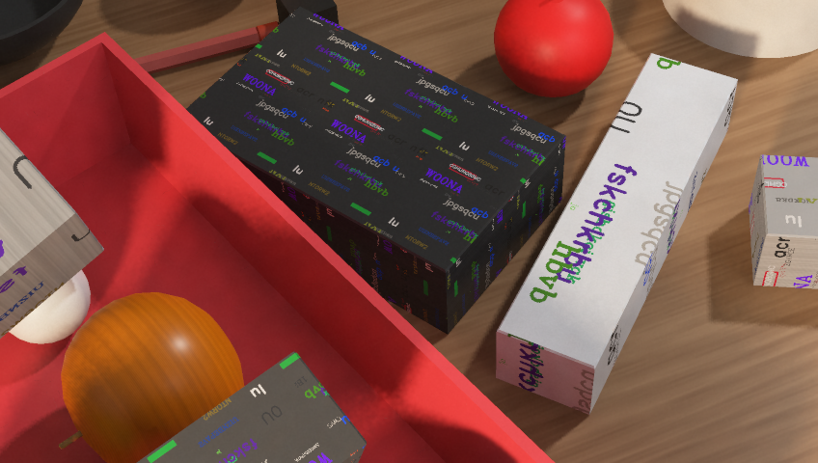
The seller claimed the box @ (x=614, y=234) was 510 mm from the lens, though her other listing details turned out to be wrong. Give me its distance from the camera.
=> Around 632 mm
